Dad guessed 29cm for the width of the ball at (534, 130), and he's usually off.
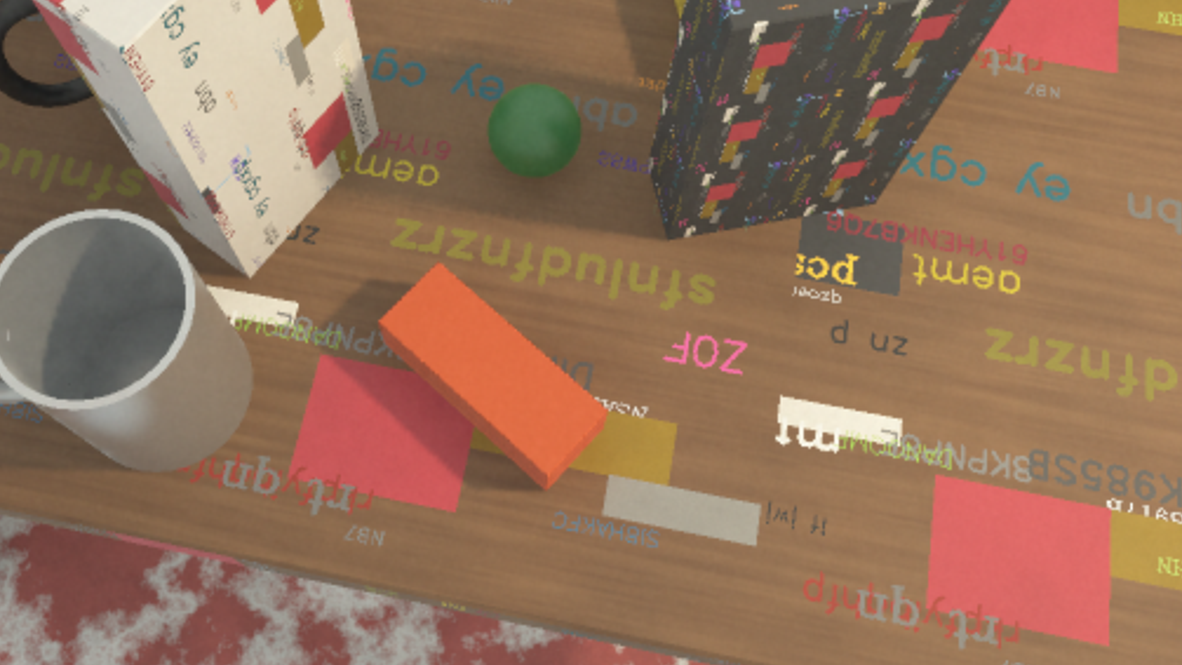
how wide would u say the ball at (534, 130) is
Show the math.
Depth ≈ 50.7 cm
Endpoints: (489, 131), (581, 131)
Size in the image = 581 - 489 = 92 px
Focal length ≈ 1230 px
Physical size = depth · size in the image / focal length = 50.7 · 92 / 1230 = 3.8 cm
